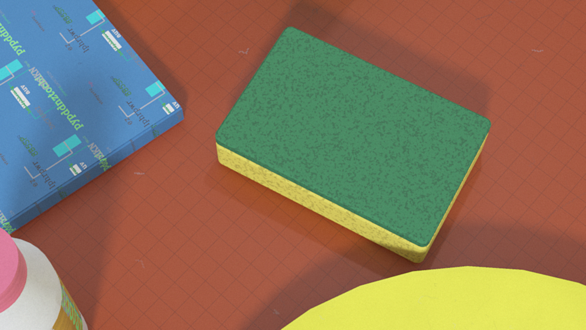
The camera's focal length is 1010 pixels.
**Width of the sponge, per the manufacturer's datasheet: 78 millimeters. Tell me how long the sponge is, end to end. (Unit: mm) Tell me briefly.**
115 millimeters.

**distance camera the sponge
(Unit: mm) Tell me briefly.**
The camera is 482 millimeters from the sponge.

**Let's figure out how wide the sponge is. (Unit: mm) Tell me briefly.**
78 millimeters

